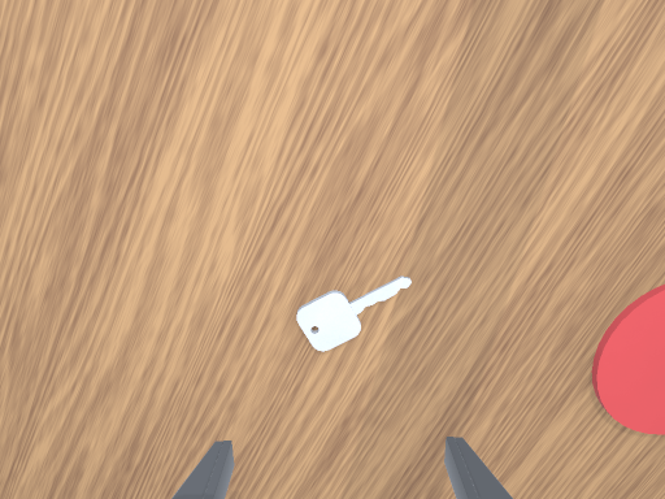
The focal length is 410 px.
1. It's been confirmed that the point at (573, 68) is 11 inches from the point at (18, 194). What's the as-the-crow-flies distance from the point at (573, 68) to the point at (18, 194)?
11 inches
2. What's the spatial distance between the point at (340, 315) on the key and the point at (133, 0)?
7.1 inches
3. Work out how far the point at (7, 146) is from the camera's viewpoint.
7.8 inches
